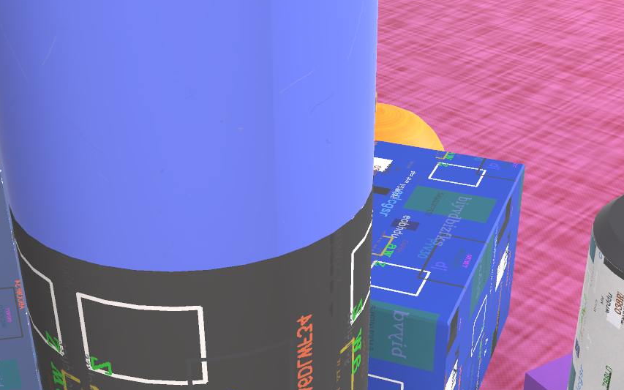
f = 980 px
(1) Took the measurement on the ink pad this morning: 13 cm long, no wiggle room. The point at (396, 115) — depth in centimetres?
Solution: 48 cm
